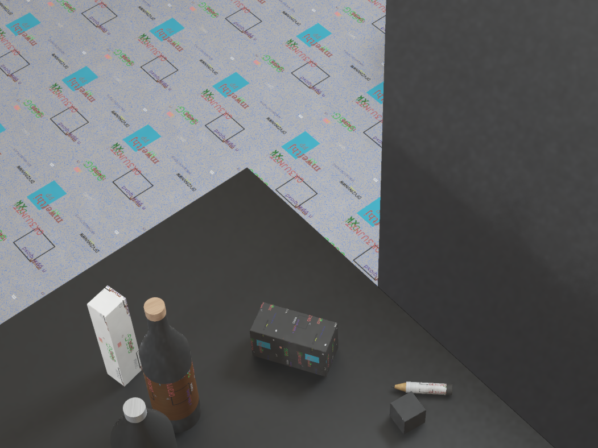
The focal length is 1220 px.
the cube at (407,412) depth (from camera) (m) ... 1.91
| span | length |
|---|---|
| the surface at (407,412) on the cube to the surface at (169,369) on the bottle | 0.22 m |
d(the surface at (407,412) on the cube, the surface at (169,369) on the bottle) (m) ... 0.22
